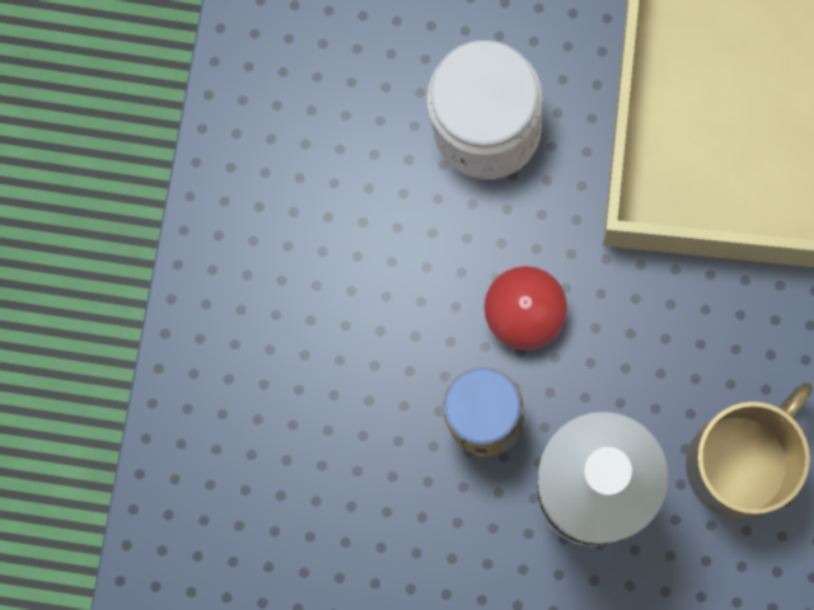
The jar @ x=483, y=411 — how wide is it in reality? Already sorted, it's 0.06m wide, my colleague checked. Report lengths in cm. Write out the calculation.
Actual span = 6.0 cm (as stated)
No estimate is needed, so the answer is 6.0 cm.
